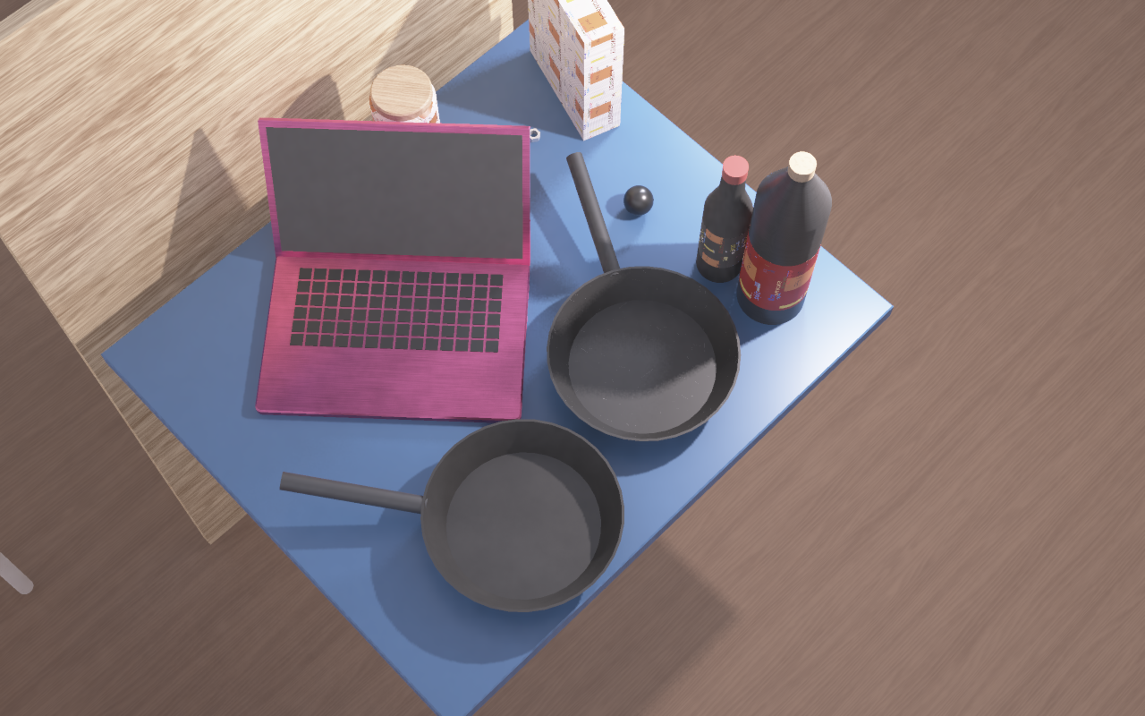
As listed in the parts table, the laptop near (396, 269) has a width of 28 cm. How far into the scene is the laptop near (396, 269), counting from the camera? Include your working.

True span = 28.0 cm, as given
Edge pixels: (274, 266), (528, 275)
Span in pixels = √((528 - 274)² + (275 - 266)²) = 254 px
Focal length ≈ 1530 px
Depth = focal length × true span / span in pixels = 1530 × 28.0 / 254 = 168.7 cm
